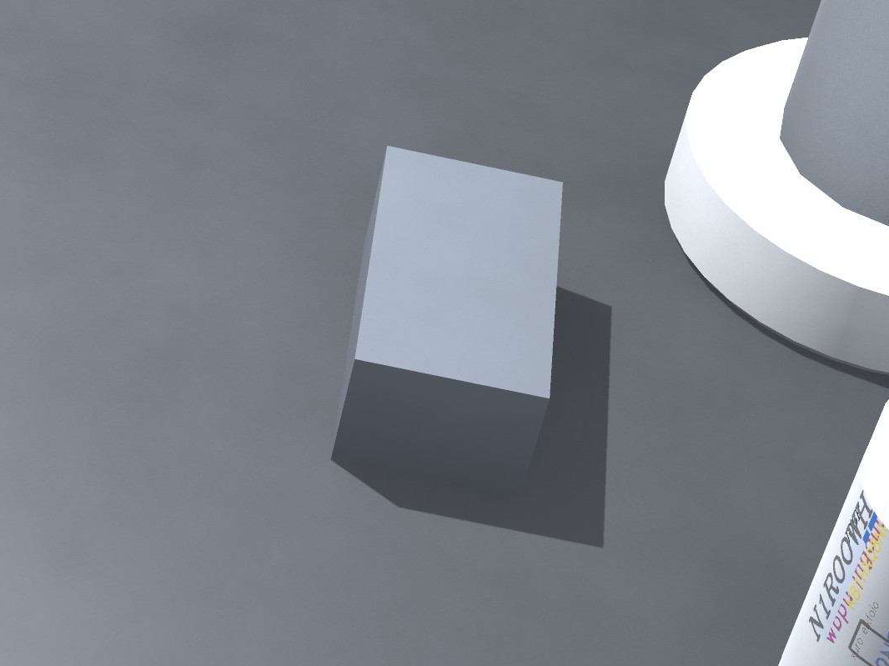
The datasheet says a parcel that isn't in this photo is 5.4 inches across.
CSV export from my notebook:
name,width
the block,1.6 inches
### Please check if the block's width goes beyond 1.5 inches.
Yes.

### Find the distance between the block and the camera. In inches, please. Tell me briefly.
It's 21.4 inches away.

